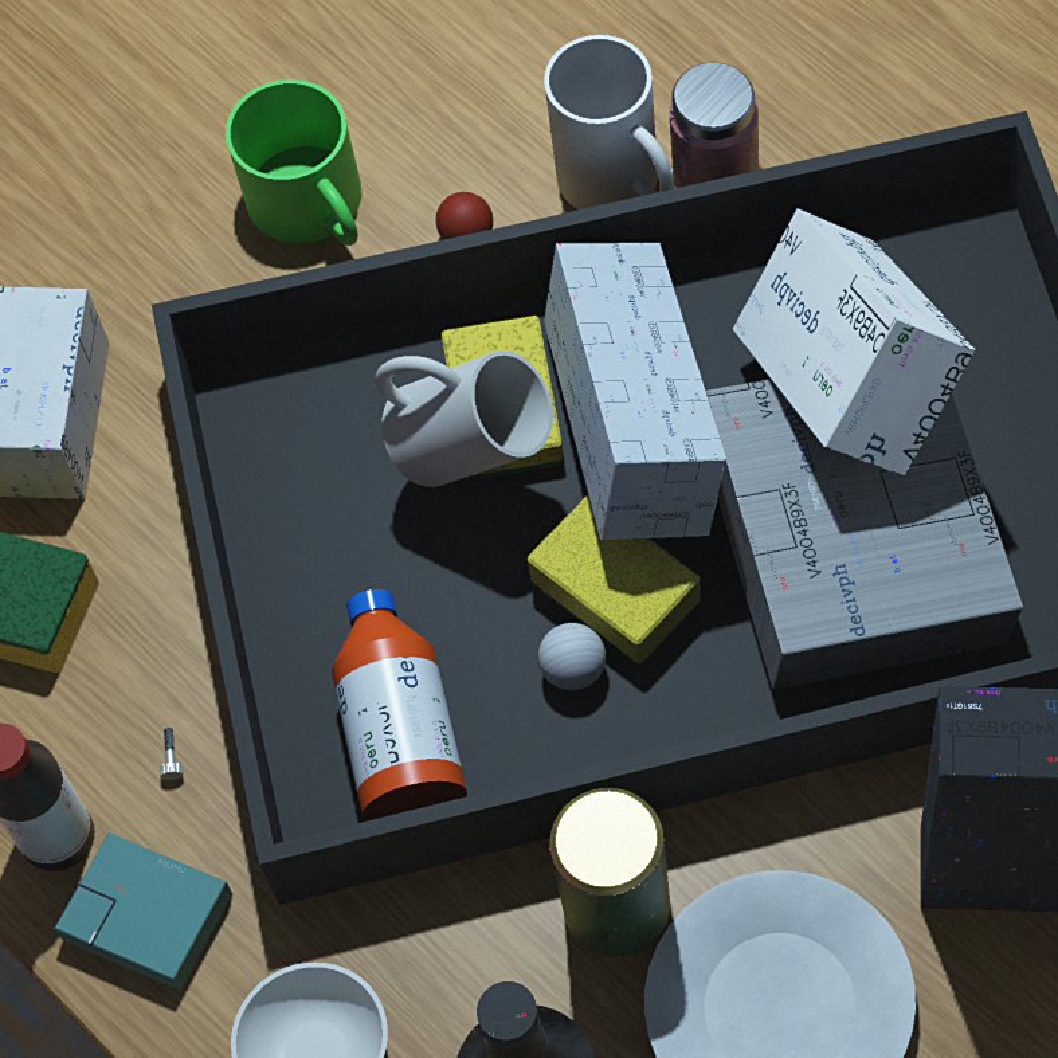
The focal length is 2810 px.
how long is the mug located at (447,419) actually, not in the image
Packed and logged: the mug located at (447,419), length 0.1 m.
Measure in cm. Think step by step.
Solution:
Real span = 10.0 cm (as stated)
So the length is 10.0 cm.
